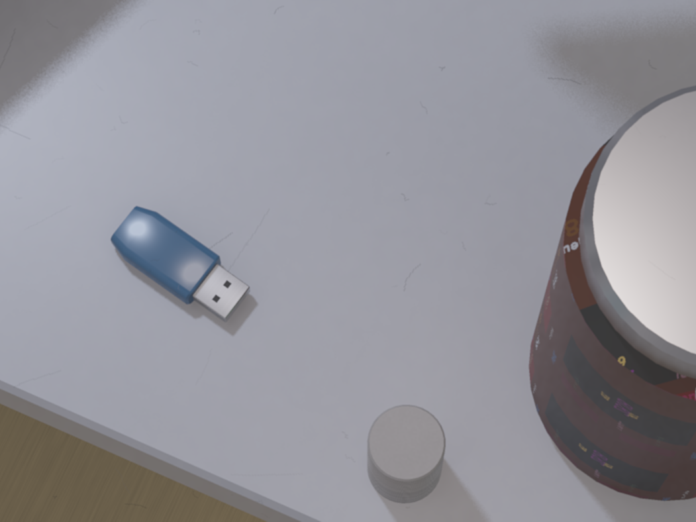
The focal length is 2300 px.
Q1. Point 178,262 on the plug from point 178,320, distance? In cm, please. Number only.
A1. 1.7

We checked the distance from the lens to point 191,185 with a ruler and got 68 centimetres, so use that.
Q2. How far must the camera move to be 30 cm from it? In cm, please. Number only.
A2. 38

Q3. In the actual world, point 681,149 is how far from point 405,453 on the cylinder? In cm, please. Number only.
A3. 13.6

